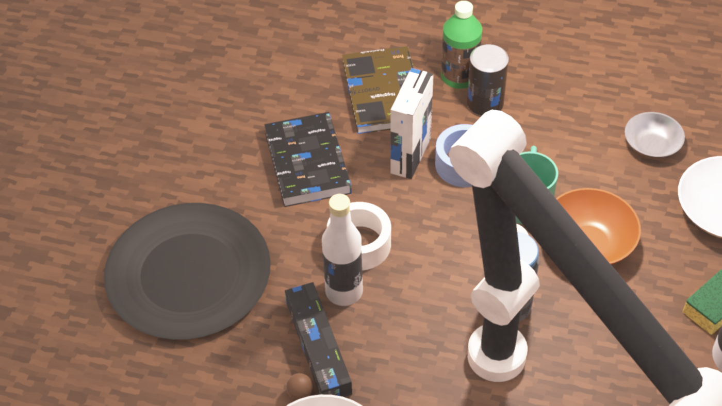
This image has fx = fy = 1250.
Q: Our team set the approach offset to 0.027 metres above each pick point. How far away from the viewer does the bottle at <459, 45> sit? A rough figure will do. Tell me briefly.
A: 2.2 metres, roughly.
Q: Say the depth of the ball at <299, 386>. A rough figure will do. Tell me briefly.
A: Depth: 1.9 metres.
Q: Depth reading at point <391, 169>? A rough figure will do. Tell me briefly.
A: Around 2.1 metres.
